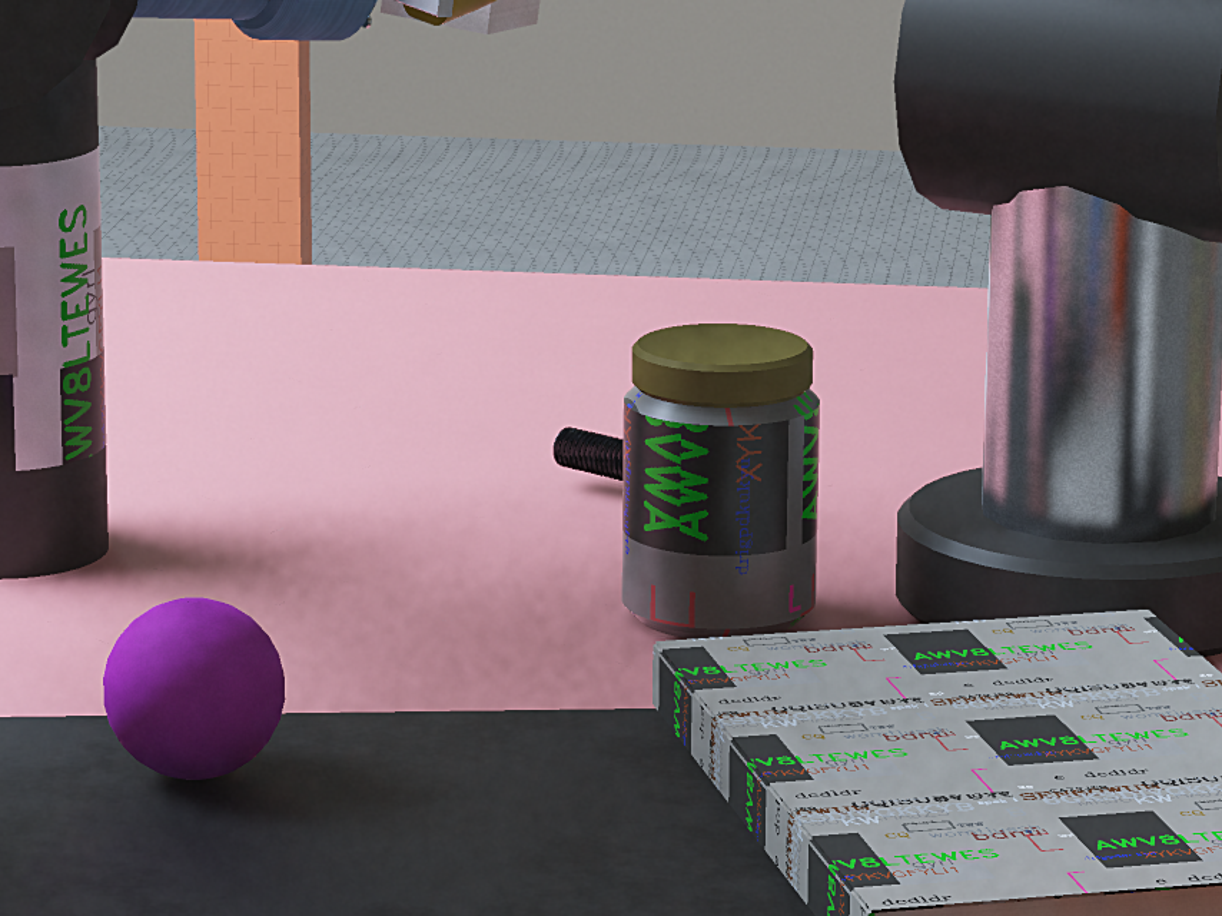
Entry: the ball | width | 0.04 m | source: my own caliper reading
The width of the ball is 0.04 m.
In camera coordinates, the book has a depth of 1.01 m.
